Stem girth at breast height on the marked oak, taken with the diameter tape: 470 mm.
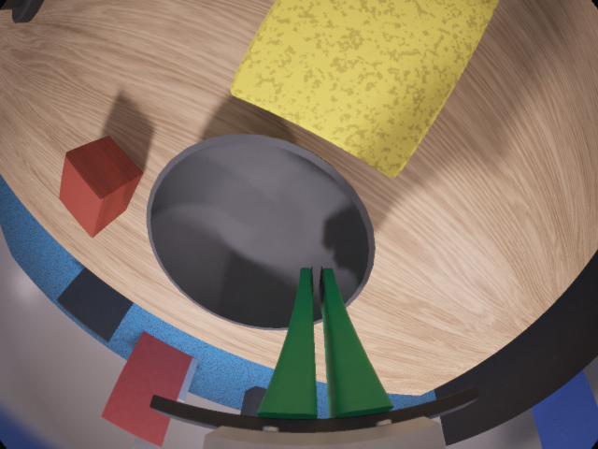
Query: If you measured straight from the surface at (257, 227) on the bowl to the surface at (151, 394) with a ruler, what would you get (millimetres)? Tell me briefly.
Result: That's roughly 2450 mm.
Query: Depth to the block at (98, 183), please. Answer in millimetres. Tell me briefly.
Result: That's 94 mm.
